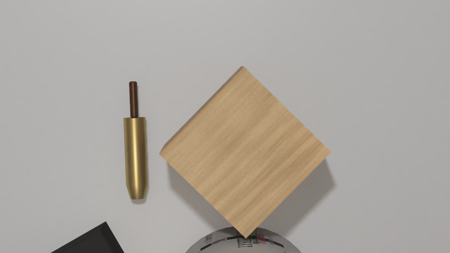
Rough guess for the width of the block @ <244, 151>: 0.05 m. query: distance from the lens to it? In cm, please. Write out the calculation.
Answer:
Real size ≈ 5.6 cm
Opposite edges: (199, 108), (288, 195)
Size in pixels = √((288 - 199)² + (195 - 108)²) = 124 px
Focal length ≈ 1070 px
Distance = focal length · real size / size in pixels = 1070 · 5.6 / 124 = 48.3 cm
